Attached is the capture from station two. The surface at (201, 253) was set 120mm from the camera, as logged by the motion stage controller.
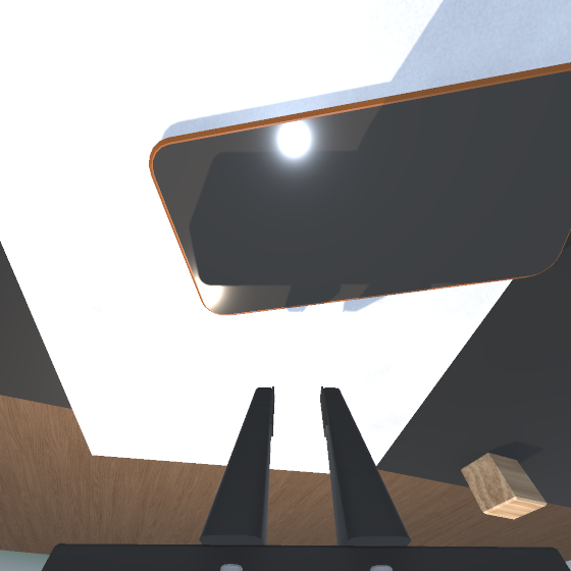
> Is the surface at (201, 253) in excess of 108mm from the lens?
Yep
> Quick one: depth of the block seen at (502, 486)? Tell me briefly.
Along the camera's viewing axis, the block seen at (502, 486) is 218mm out.
